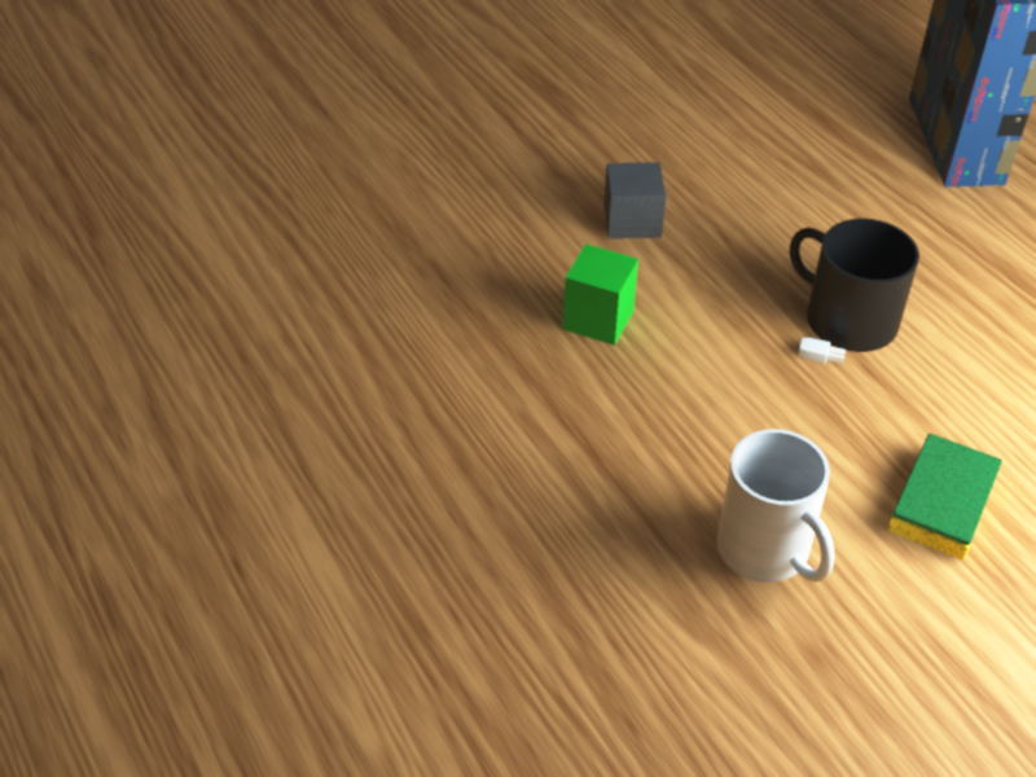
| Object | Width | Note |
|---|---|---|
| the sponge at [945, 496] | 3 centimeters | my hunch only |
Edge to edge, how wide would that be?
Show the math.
Distance ~ 118.6 cm
Edges: (907, 480), (983, 510)
Span in the image = sqrt((983 - 907)**2 + (510 - 480)**2) = 82 px
Focal length ~ 1430 px
Real span = distance * span in the image / focal length = 118.6 * 82 / 1430 = 6.8 cm
